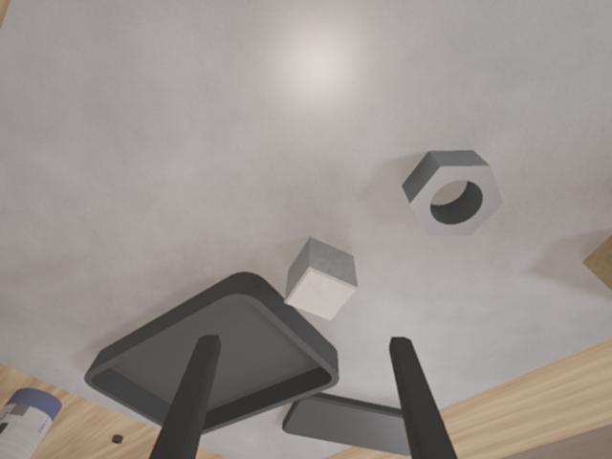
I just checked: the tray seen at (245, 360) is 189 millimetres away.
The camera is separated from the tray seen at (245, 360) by 189 millimetres.
